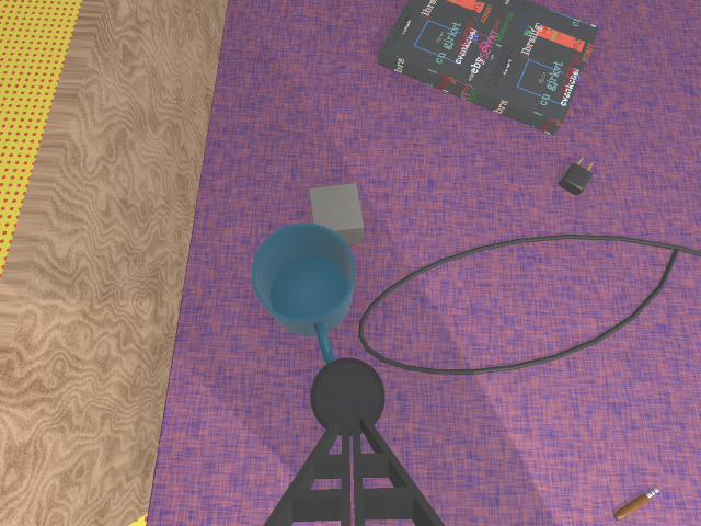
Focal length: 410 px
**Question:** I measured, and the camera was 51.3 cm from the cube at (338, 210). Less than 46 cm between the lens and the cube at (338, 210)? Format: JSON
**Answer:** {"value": false}

